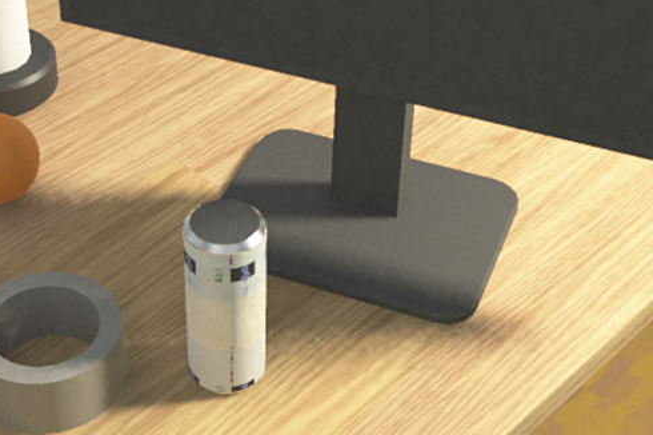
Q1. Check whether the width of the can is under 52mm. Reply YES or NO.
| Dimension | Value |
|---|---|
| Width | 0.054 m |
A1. NO

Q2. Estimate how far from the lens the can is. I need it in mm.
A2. About 922mm

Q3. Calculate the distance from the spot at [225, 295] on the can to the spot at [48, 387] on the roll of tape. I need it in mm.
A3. About 136mm

